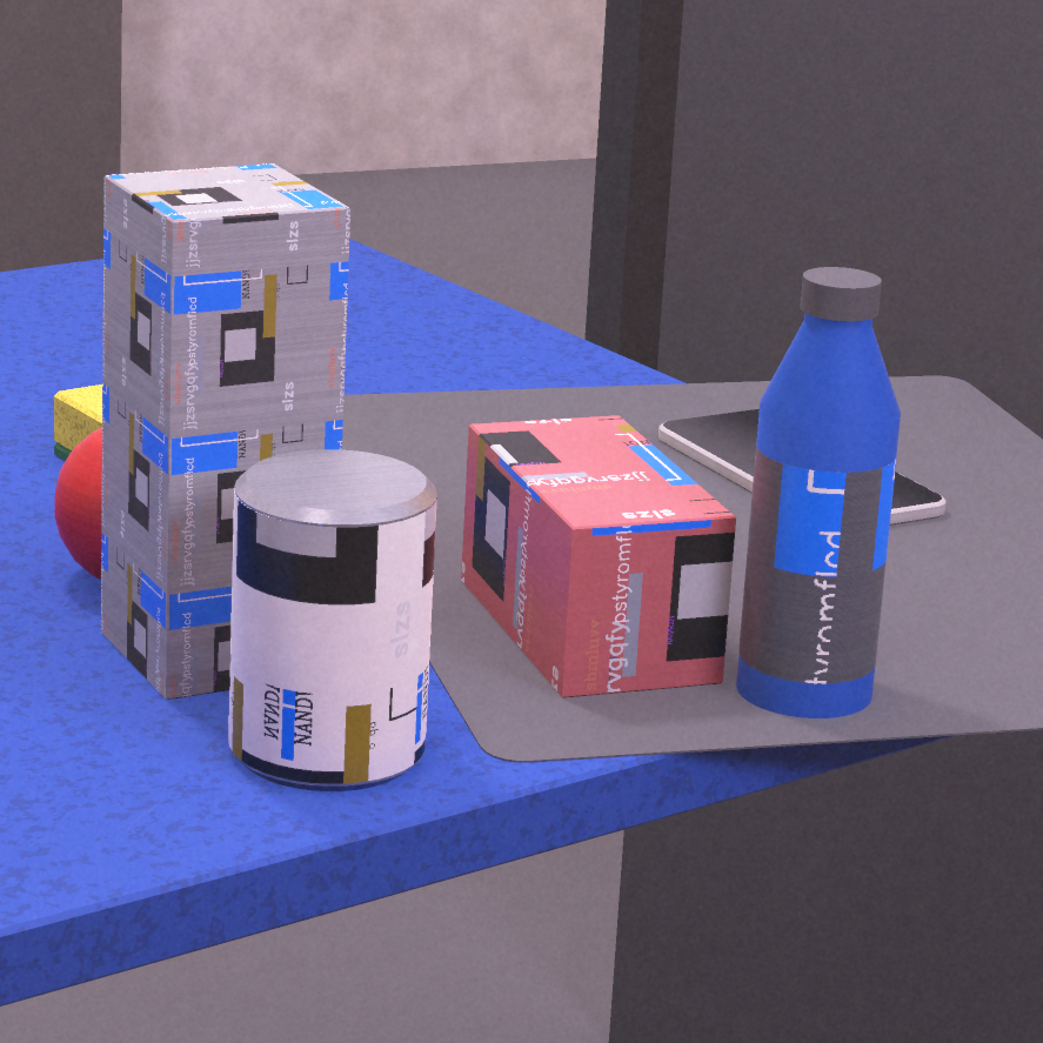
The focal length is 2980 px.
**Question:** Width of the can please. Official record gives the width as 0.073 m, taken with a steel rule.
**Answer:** 0.073 m.

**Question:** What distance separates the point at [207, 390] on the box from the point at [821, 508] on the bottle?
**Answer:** 0.241 m.

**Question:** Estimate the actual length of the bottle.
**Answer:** 0.178 m.

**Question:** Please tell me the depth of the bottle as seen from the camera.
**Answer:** 1.153 m.

